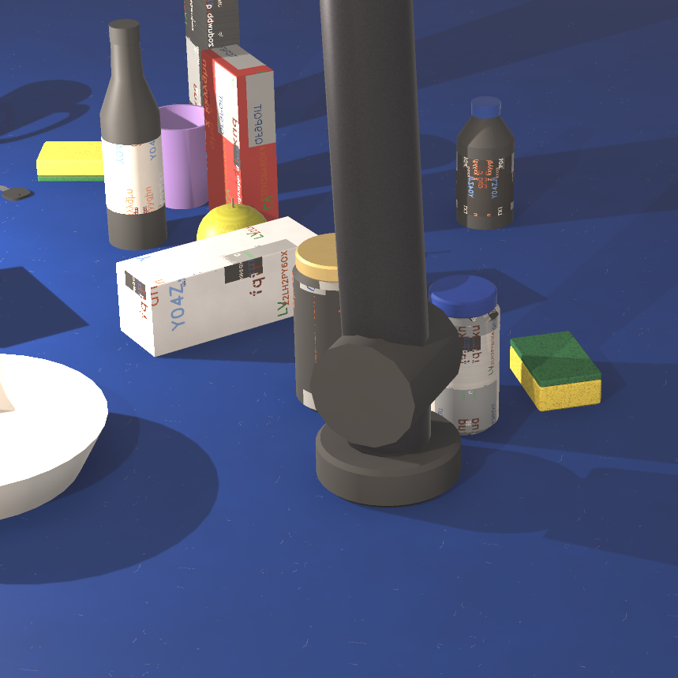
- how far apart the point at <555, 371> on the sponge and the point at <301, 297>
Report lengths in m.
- Around 0.23 m
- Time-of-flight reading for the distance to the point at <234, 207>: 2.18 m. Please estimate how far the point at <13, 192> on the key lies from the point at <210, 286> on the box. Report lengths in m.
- Around 0.43 m
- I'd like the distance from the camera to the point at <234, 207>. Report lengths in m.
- 2.18 m
